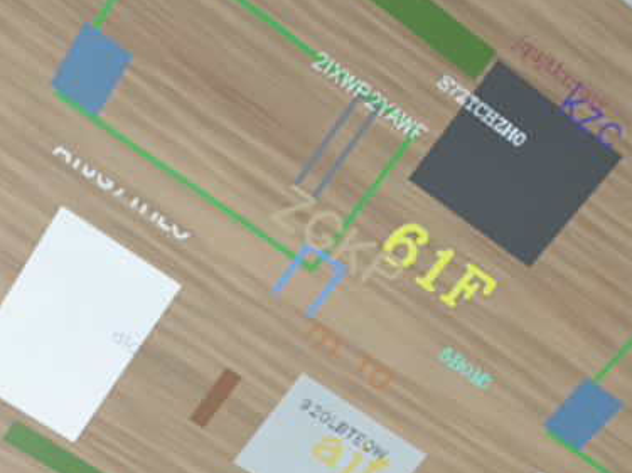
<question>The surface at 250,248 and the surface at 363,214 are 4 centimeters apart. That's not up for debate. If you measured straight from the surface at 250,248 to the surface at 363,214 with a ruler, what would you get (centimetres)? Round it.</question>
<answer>4 centimeters</answer>
